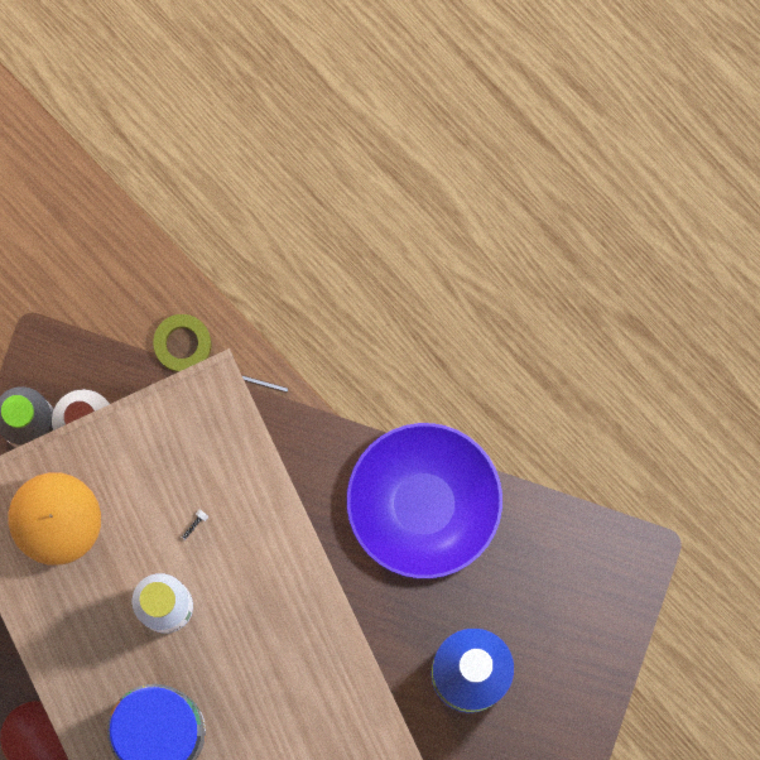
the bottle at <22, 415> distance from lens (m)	3.99
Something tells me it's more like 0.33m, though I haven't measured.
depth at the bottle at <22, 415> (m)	3.99
